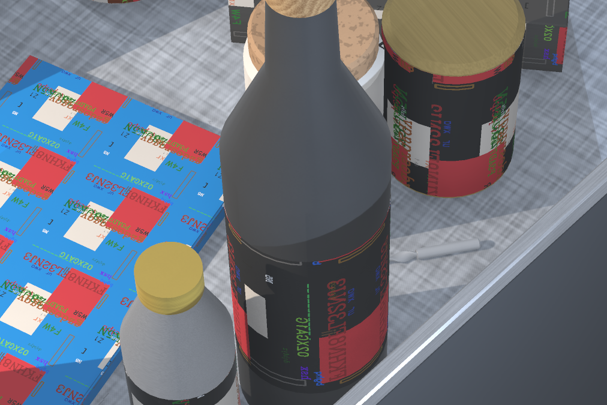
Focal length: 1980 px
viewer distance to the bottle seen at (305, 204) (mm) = 847
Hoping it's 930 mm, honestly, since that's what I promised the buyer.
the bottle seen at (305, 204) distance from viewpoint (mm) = 847
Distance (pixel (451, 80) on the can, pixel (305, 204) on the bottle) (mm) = 184
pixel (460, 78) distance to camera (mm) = 1001
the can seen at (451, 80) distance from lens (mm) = 1003
